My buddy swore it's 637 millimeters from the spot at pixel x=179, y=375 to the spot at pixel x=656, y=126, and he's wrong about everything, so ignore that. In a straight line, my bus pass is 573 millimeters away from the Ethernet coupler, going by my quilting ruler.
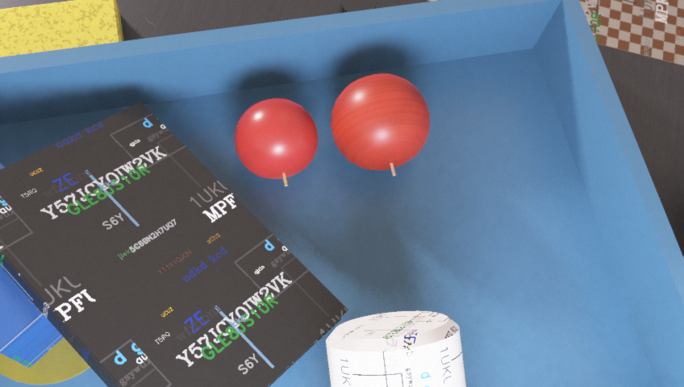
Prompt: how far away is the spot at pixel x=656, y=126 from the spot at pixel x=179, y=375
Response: 462 millimeters

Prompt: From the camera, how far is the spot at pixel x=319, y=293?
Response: 510 millimeters

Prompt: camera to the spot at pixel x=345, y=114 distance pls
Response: 545 millimeters

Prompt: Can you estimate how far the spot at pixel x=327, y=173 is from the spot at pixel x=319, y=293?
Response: 120 millimeters

